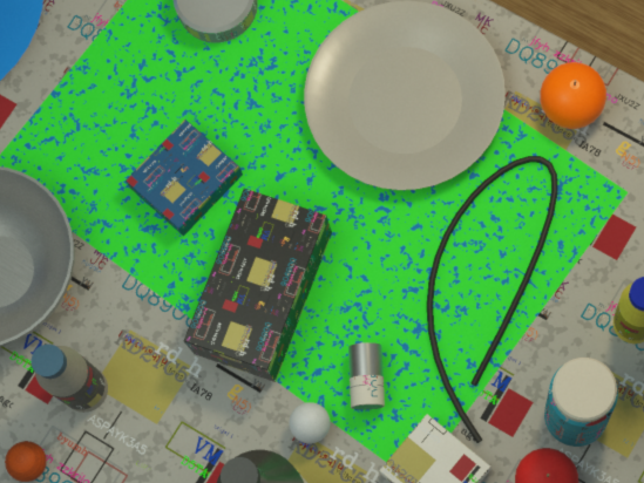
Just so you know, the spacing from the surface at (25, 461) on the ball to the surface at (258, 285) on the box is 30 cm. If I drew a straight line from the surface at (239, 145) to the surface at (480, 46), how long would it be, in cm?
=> 29
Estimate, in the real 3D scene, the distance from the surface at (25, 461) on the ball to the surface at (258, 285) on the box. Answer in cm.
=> 30
